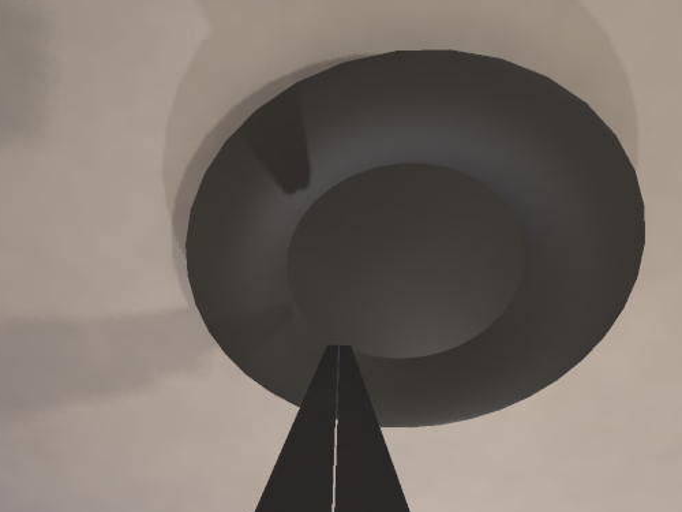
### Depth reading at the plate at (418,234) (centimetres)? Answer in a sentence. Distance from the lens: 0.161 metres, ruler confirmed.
The camera is 16.1 cm from the plate at (418,234).

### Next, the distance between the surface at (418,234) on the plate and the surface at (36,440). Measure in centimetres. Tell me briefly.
Straight line: 26.3 cm.

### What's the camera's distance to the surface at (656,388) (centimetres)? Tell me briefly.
Depth: 20.7 cm.

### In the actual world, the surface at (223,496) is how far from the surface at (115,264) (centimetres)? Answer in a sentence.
It comes to 18.7 cm.

